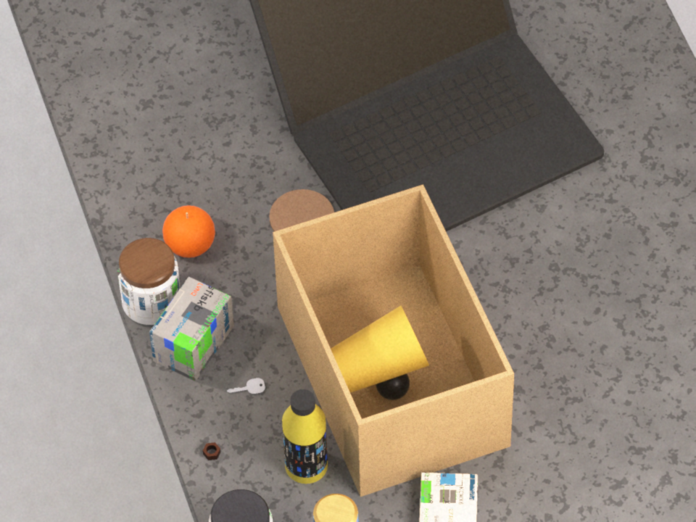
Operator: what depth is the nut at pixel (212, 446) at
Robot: 388 cm
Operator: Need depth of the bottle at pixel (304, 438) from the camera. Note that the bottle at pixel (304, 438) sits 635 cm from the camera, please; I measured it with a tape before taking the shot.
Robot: 635 cm
